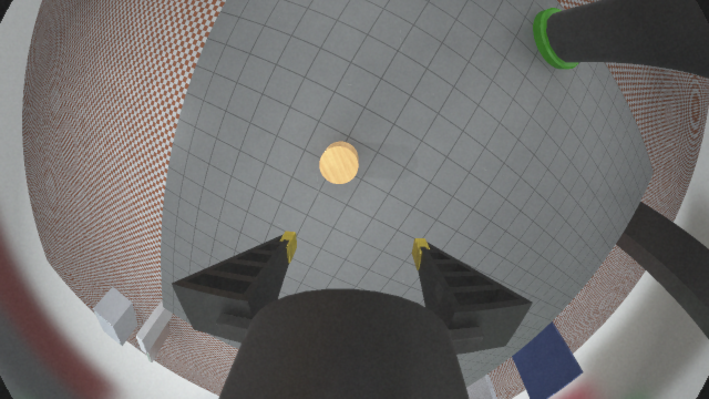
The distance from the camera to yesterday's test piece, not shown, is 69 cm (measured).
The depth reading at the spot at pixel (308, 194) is 31 cm.
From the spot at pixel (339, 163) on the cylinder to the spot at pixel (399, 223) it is 12 cm.
